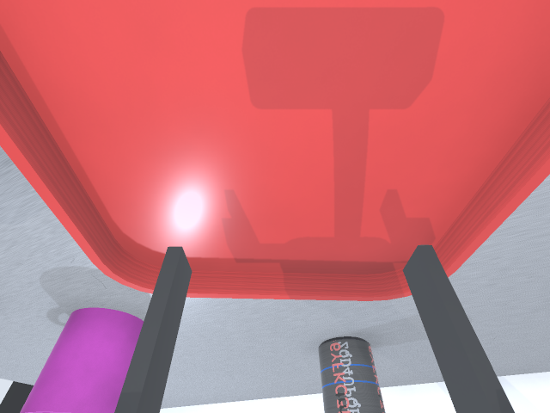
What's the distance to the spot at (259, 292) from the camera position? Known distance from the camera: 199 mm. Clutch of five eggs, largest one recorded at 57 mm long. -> 199 mm.
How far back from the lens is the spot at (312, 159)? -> ~135 mm.
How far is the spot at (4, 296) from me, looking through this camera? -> ~246 mm.
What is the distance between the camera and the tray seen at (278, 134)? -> ~126 mm.
